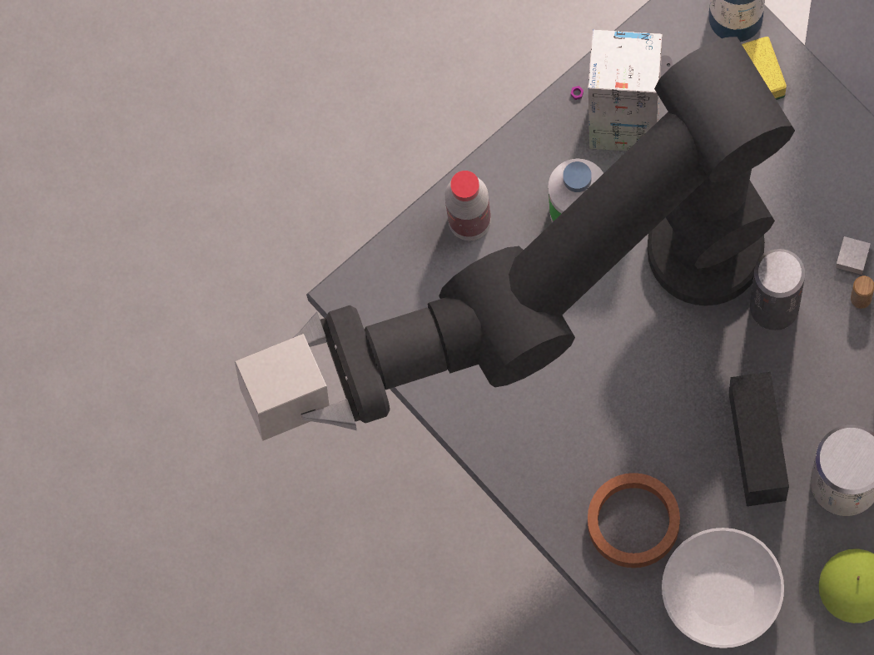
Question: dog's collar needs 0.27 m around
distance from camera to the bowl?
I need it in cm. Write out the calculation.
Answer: True size: about 12.7 cm
Edges: (668, 560), (777, 615)
Size in the image = sqrt((777 - 668)^2 + (615 - 560)^2) = 122 px
Focal length: about 3550 px
Distance from the camera = focal length * true size / size in the image = 3550 * 12.7 / 122 = 369.5 cm
